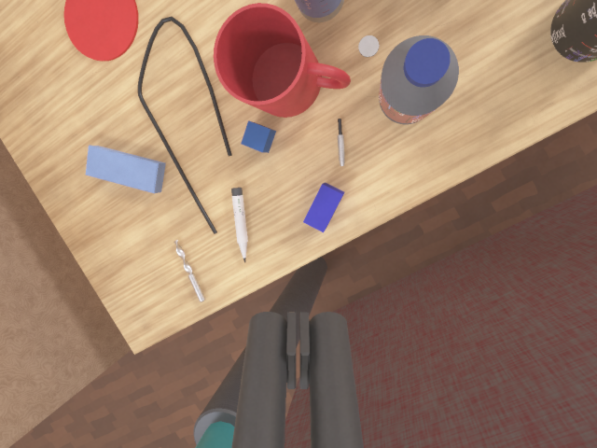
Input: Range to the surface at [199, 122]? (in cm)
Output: 45.5 cm.
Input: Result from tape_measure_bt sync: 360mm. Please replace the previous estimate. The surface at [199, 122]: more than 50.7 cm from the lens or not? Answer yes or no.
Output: No.
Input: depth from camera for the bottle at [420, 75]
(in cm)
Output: 20.8 cm.
